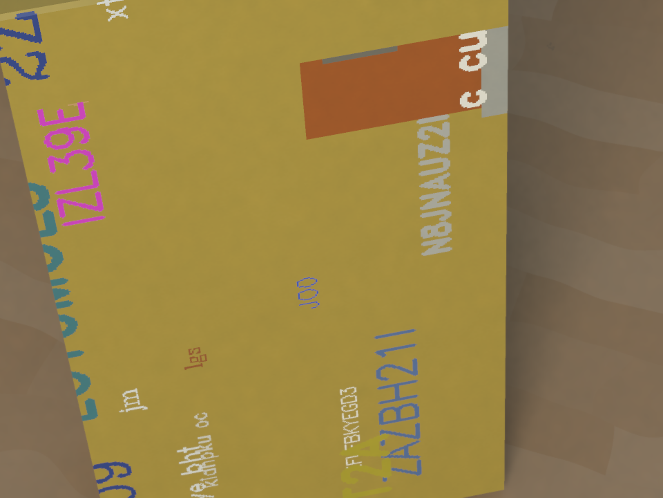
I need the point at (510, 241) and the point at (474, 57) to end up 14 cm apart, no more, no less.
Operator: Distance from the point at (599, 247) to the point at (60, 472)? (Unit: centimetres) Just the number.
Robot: 14.2
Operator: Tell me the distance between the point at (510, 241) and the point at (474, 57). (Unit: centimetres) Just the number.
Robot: 16.5
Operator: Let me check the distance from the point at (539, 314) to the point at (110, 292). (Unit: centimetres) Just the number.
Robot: 14.7
